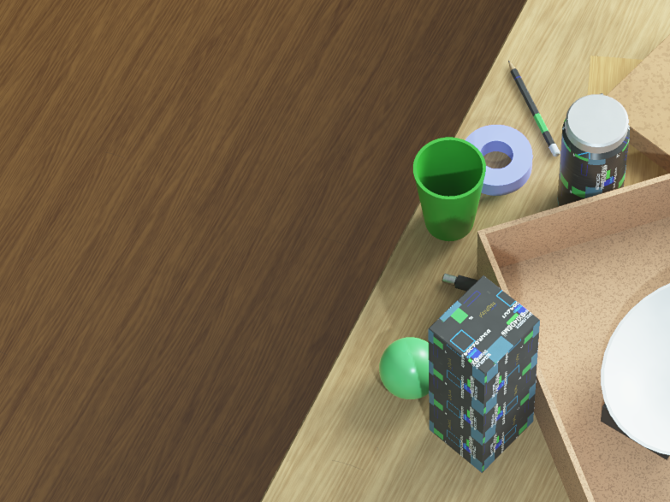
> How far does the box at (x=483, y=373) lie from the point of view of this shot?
2.15 metres
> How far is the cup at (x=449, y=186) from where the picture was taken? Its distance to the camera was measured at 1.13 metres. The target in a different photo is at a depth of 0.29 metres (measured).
1.13 metres
